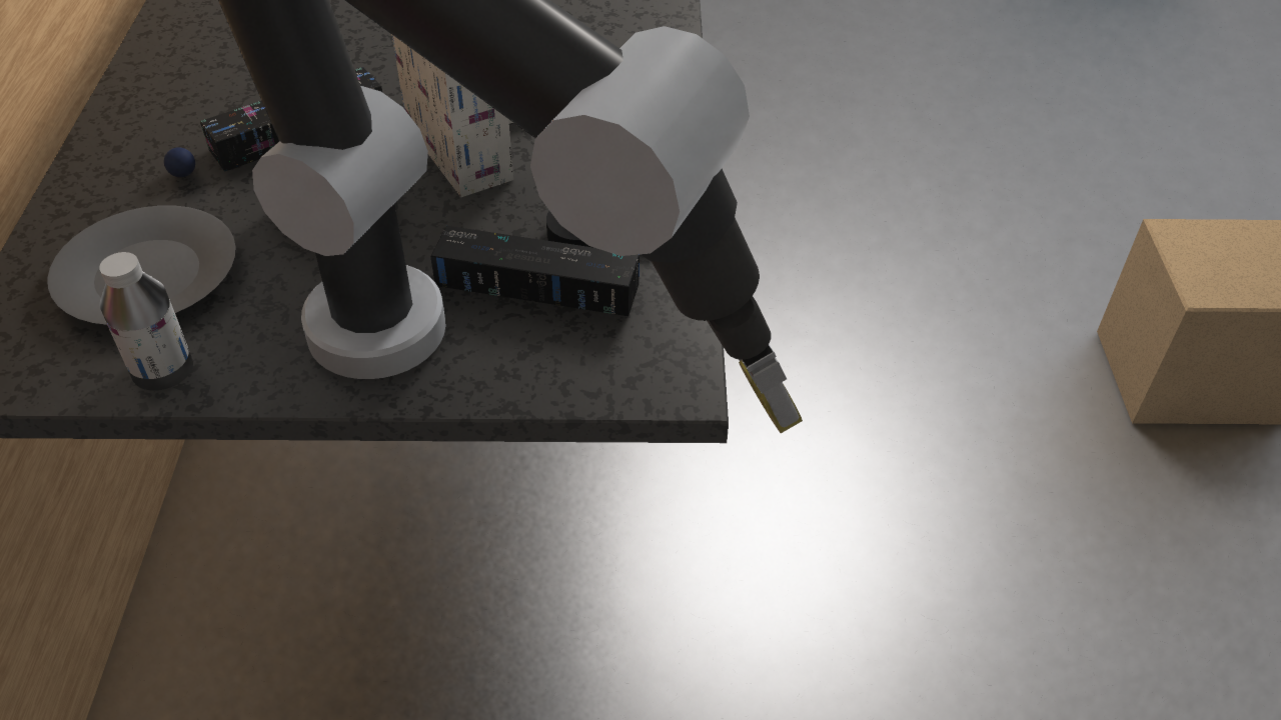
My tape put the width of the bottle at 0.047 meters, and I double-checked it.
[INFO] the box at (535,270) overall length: 0.176 meters.
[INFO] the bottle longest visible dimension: 0.115 meters.
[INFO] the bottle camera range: 0.869 meters.
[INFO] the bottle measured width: 0.047 meters.
